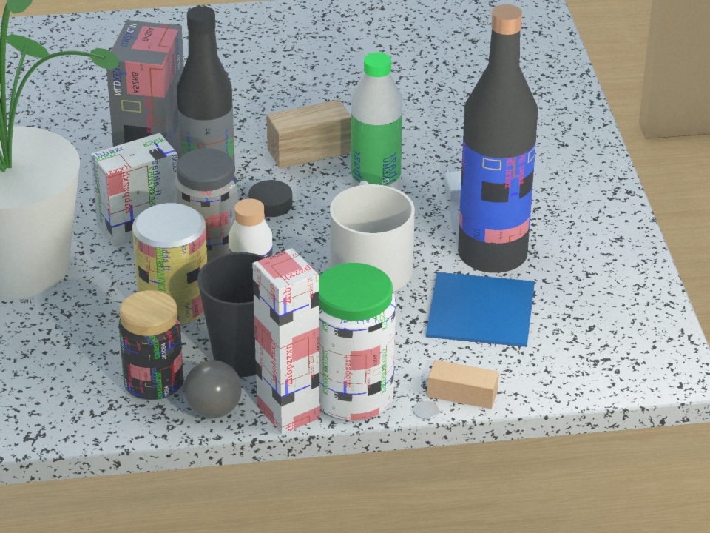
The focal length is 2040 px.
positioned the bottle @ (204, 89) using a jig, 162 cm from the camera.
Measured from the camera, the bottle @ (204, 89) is 162 cm away.
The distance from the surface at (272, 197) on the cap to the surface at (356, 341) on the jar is 28 cm.
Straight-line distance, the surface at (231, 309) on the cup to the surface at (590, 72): 53 cm.
